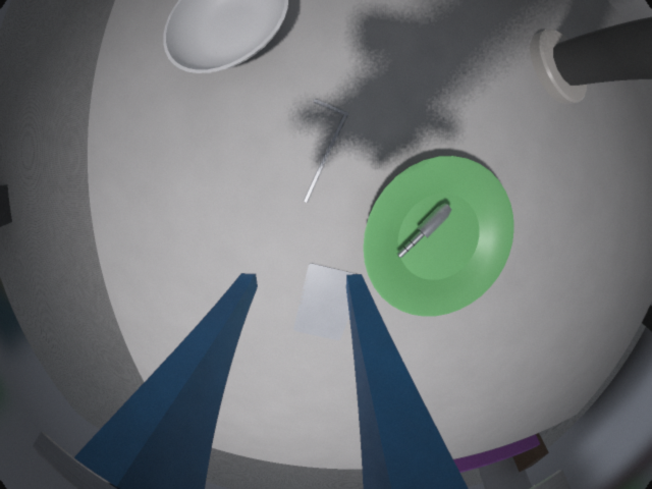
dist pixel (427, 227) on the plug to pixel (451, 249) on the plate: 1.8 in.
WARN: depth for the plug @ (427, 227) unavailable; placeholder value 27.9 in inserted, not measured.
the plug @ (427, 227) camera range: 7.9 in.
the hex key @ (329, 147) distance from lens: 7.7 in.
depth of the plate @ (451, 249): 8.8 in.
